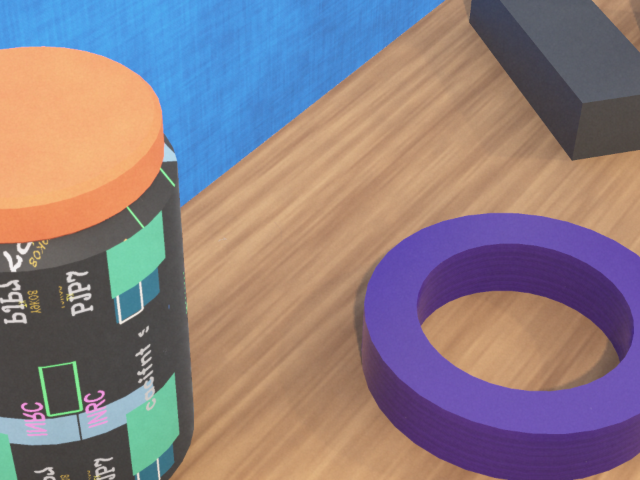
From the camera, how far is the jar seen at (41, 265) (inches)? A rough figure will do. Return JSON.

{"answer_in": 12}

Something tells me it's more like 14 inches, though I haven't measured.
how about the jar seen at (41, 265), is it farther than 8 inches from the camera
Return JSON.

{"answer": true}

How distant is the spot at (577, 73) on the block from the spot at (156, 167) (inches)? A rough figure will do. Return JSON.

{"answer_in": 11}

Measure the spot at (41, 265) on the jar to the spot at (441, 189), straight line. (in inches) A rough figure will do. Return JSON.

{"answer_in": 10}

